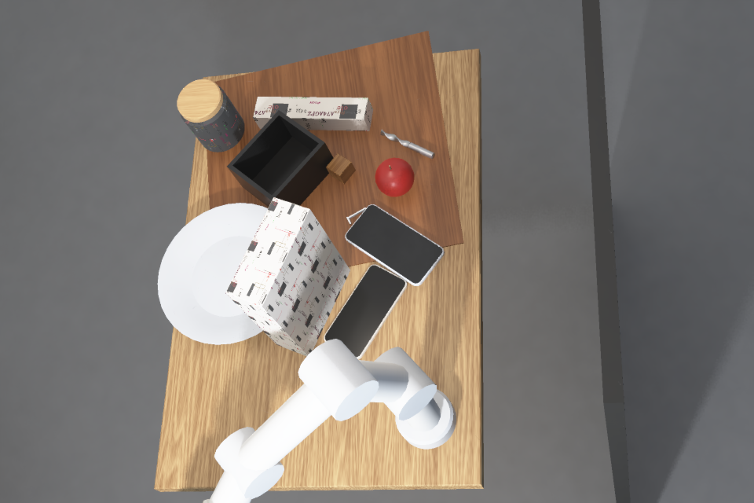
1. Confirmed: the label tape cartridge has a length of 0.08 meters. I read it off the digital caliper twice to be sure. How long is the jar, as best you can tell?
0.13 meters.
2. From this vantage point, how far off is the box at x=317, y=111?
1.75 meters.
